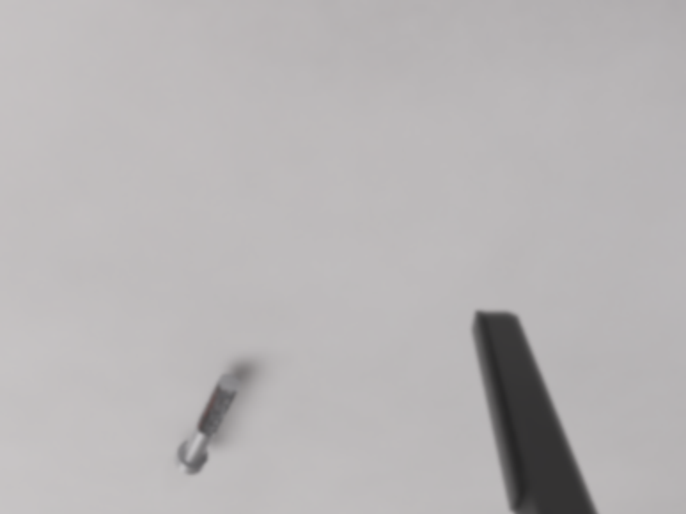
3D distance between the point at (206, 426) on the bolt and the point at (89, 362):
4 centimetres.
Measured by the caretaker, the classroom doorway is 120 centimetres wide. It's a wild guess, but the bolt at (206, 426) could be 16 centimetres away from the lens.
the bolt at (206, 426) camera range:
23 centimetres.
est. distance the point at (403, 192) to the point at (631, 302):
7 centimetres.
